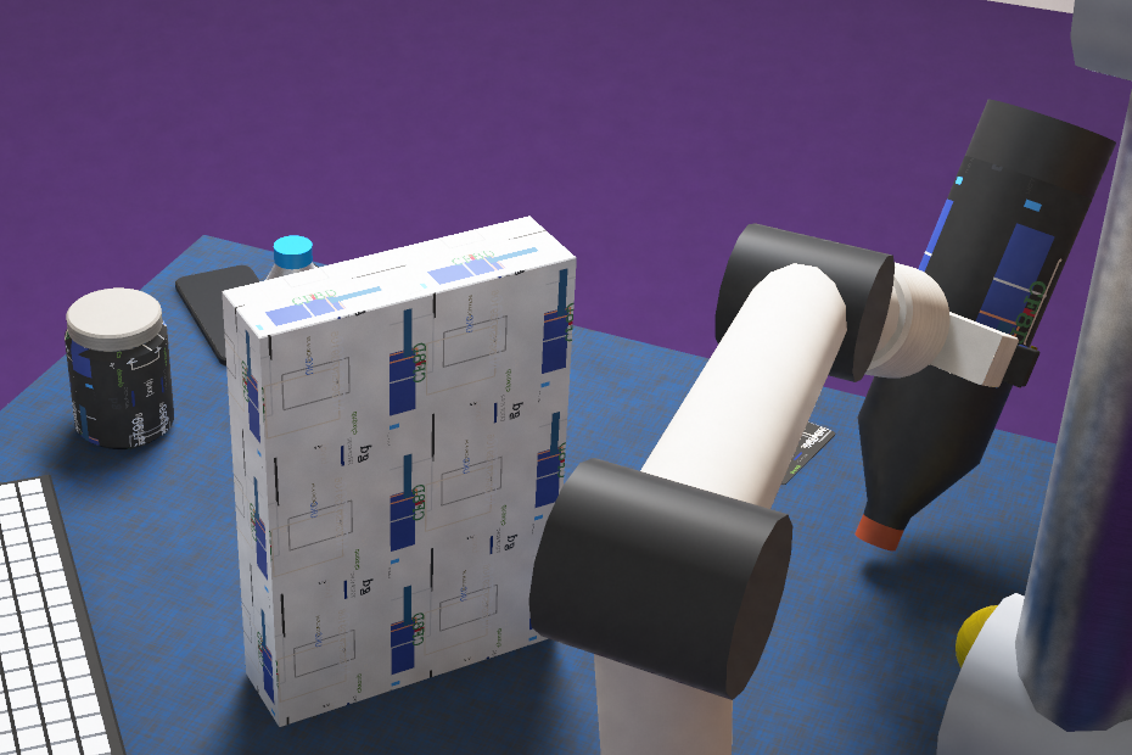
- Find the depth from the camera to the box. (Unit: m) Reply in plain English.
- Around 1.172 metres.
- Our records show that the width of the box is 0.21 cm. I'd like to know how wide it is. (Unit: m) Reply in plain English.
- 0.21 cm can't be right. It looks like about 0.213 metres.
